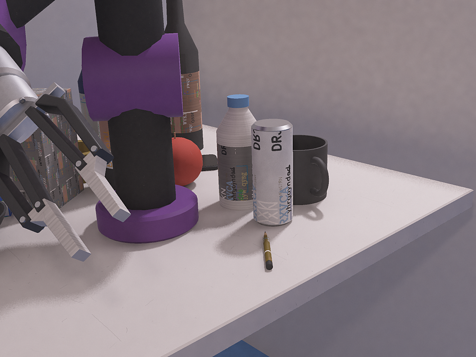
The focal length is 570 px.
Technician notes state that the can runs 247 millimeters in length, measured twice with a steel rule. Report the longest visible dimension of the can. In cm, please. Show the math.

Real span ~ 24.7 cm, as given
So the length is 24.7 cm.
